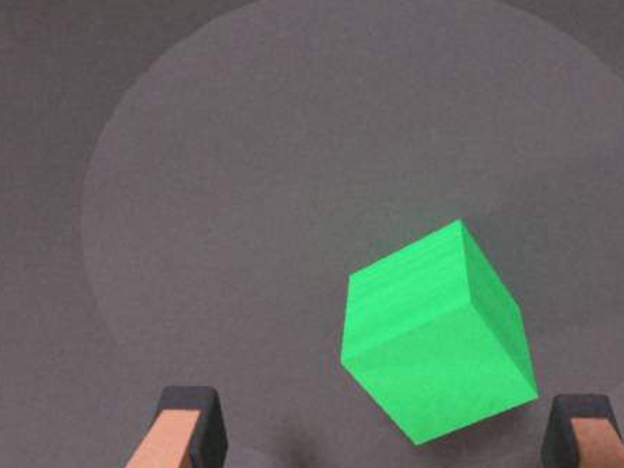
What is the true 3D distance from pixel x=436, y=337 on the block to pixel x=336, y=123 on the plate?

Approx. 4.8cm.

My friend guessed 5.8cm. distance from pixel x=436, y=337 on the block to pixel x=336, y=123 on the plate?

Approx. 4.8cm.

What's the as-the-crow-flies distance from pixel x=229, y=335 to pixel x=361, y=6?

Approx. 8.8cm.

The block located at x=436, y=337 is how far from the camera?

Approx. 13.1cm.

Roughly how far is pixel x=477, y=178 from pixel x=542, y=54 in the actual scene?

Approx. 2.8cm.

